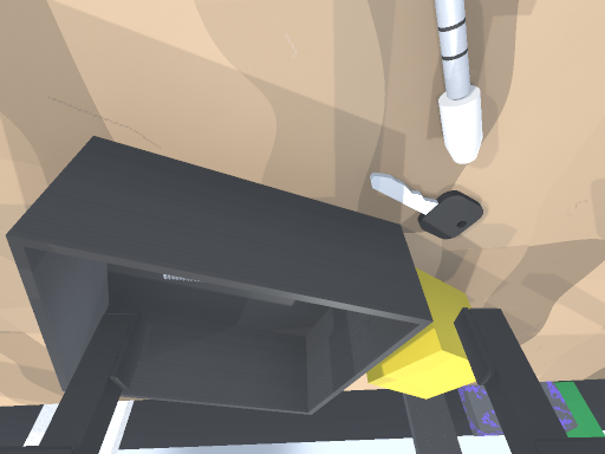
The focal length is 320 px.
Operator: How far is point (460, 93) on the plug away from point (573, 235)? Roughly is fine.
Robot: 11 cm.
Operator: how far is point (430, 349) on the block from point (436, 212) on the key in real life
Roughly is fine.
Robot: 6 cm.
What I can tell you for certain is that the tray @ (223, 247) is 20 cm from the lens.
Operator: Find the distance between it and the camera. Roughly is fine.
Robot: 20 cm.
